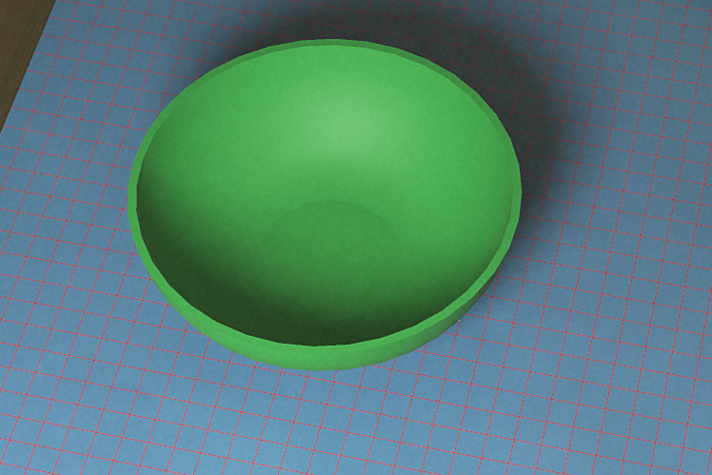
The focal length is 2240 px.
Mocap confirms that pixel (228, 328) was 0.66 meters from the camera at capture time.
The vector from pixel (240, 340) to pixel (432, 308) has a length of 0.07 meters.
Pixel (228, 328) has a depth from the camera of 0.66 meters.
